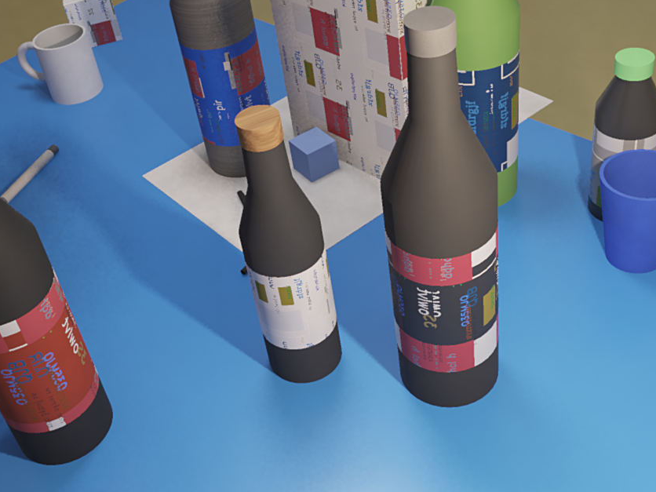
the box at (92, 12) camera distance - 46.6 in
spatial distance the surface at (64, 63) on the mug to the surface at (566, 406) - 28 in
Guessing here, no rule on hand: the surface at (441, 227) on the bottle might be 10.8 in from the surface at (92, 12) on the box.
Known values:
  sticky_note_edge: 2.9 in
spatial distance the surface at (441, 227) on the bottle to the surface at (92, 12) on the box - 30.7 in
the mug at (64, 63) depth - 42 in
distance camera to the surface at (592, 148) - 31.2 in
